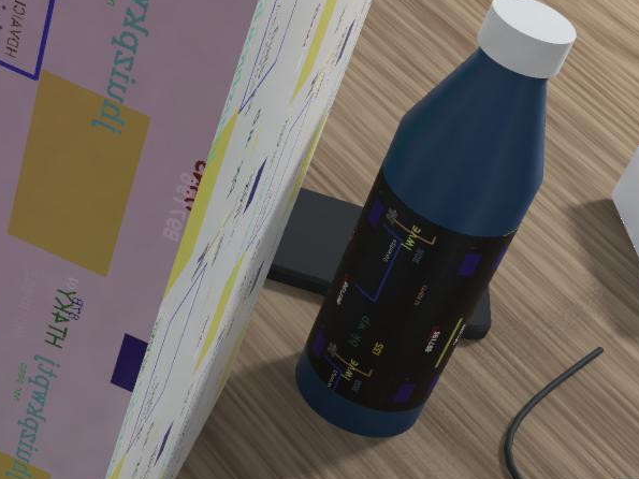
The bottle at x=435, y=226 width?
It measures about 0.053 metres.

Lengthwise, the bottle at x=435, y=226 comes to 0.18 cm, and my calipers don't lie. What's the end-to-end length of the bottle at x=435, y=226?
I think there's been a mix-up: it looks like 0.178 metres, not 0.18 cm.

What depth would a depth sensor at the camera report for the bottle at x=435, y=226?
About 0.459 metres.

